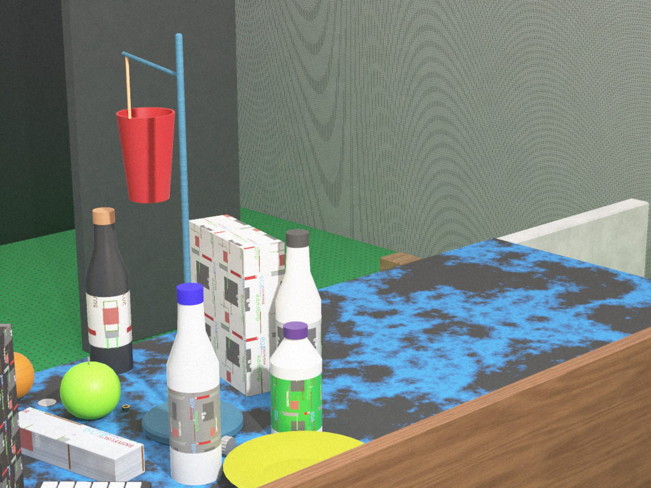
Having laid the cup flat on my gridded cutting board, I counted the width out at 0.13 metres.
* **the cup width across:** 0.13 metres
